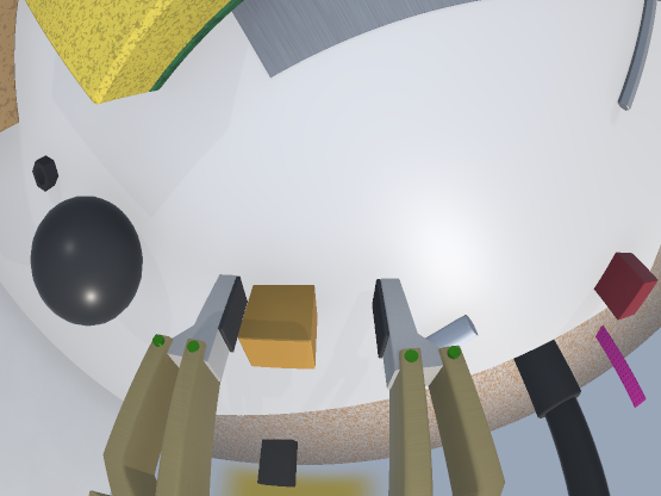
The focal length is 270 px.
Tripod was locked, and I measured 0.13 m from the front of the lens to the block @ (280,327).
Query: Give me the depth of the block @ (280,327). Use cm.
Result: 13cm.
